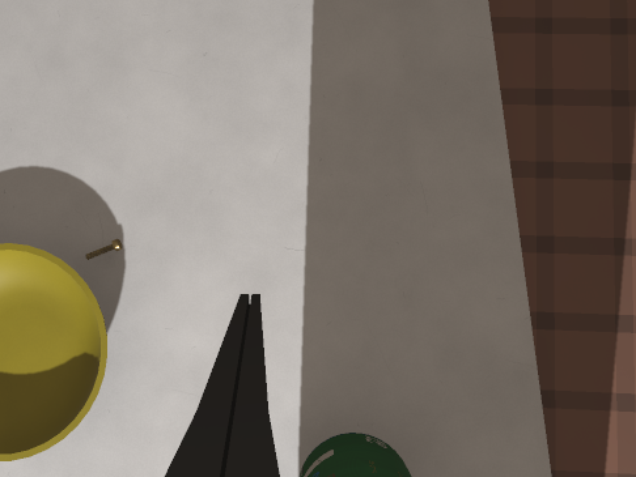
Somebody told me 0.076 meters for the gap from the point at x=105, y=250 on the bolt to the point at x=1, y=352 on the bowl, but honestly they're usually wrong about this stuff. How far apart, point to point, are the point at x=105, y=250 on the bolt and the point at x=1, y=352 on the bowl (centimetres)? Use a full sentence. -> The 3D distance between the point at x=105, y=250 on the bolt and the point at x=1, y=352 on the bowl comes to 7cm.
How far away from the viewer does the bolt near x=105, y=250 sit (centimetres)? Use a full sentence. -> Seen from the camera, the bolt near x=105, y=250 lies at a depth of 23.9cm.
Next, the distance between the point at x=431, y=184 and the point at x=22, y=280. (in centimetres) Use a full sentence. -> Taking depth into account, the point at x=431, y=184 and the point at x=22, y=280 are 20.5cm apart.
